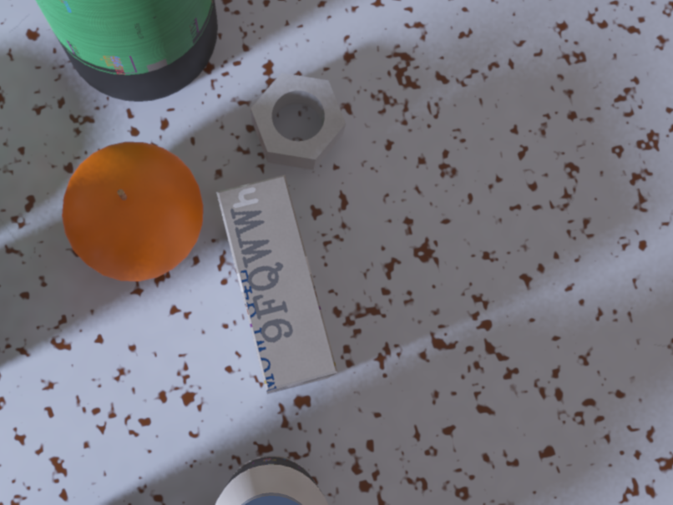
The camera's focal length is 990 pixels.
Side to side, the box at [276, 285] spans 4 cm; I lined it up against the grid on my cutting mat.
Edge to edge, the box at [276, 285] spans 4 cm.
